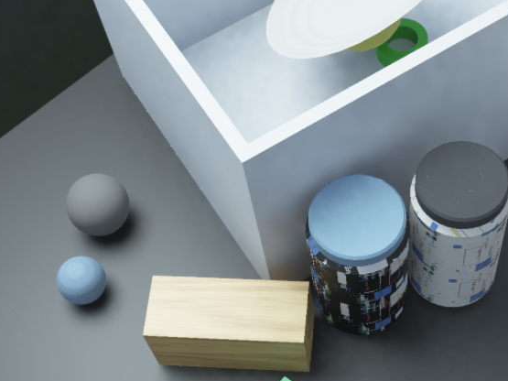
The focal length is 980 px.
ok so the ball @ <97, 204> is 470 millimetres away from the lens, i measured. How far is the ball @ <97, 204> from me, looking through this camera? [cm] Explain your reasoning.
Depth: about 47.0 cm, as given
There's nothing to calculate: the depth is 47.0 cm.
